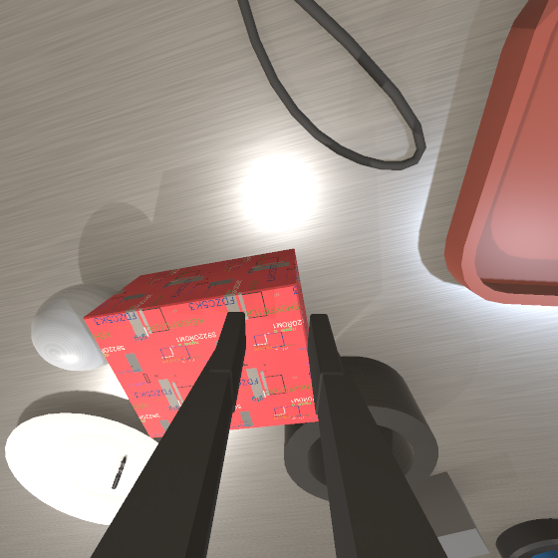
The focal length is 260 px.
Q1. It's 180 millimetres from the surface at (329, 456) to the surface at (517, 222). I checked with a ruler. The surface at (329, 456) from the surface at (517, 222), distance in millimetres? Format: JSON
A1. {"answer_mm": 180}

